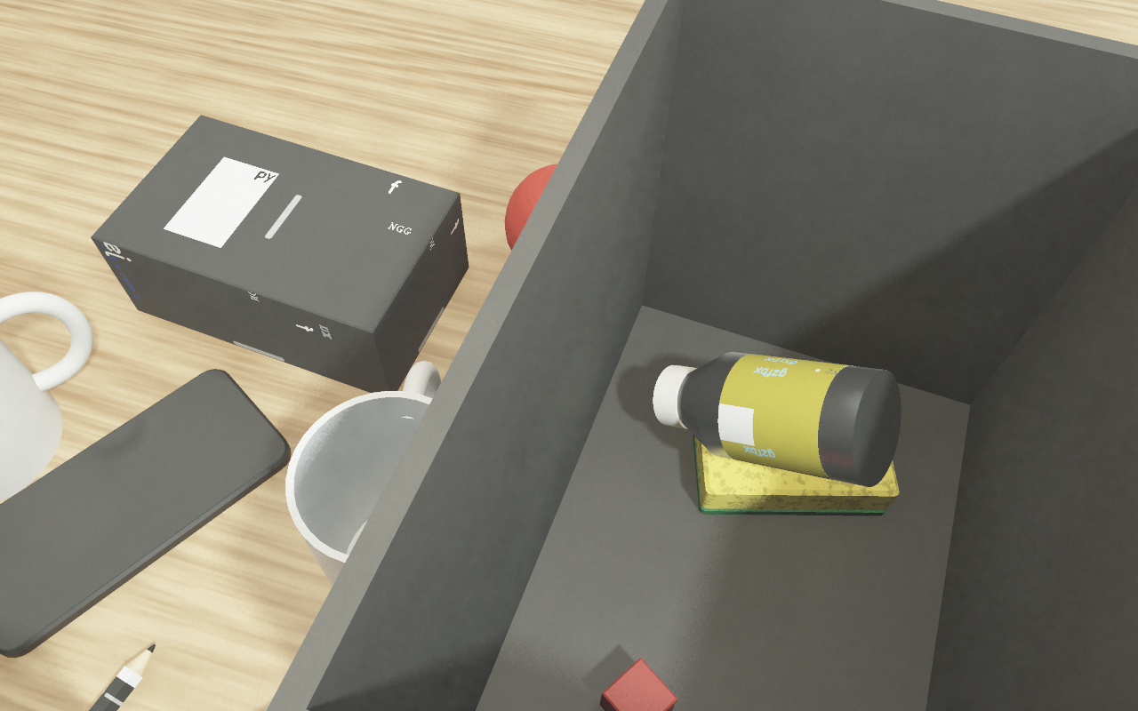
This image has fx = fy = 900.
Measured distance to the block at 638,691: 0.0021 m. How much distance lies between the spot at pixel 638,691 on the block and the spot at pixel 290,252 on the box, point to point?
0.268 m
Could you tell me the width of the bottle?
0.048 m
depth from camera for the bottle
0.377 m
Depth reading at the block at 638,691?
About 0.377 m, going by the photo. Is 0.0021 m a typo?
